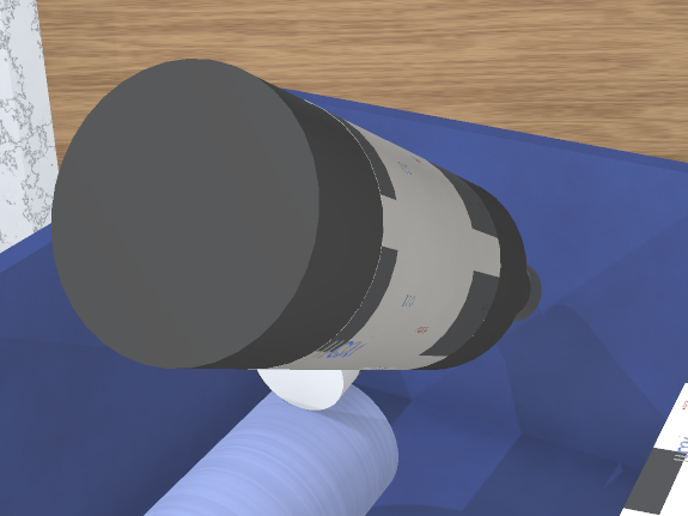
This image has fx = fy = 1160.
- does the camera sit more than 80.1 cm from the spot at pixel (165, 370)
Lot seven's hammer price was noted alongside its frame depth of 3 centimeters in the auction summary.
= no
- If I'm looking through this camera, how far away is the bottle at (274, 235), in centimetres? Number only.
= 27.2
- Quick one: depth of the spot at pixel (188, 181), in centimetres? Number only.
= 28.2
